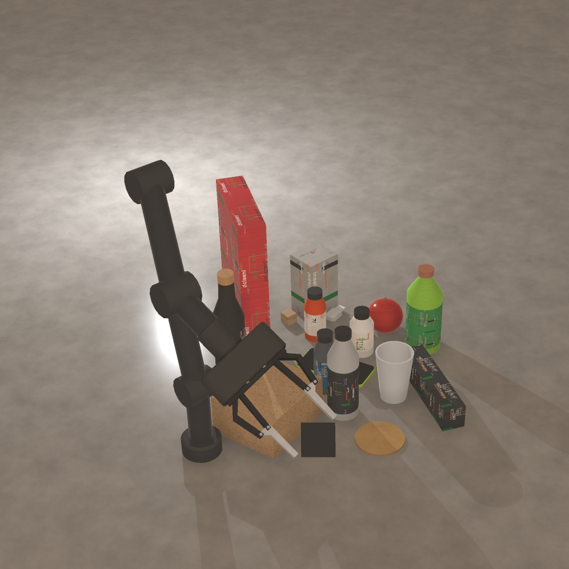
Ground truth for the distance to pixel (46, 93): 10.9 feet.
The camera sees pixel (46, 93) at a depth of 10.9 feet.
